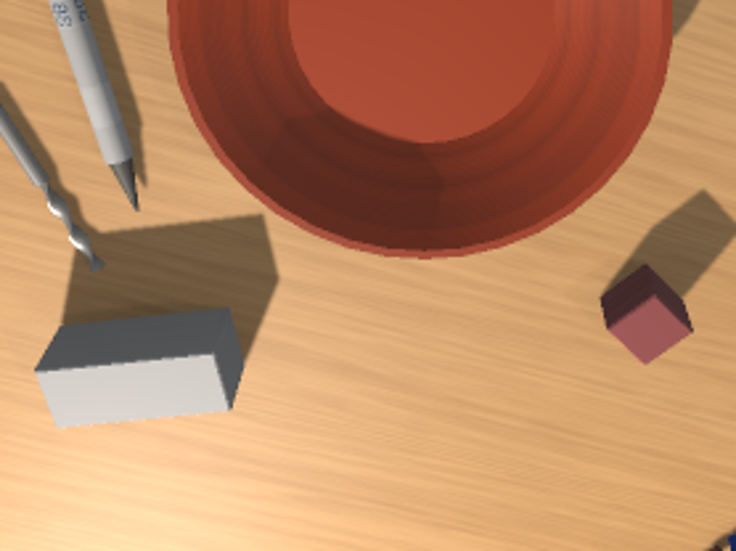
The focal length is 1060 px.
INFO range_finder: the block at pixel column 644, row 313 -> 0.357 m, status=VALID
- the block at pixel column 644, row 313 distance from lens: 0.357 m
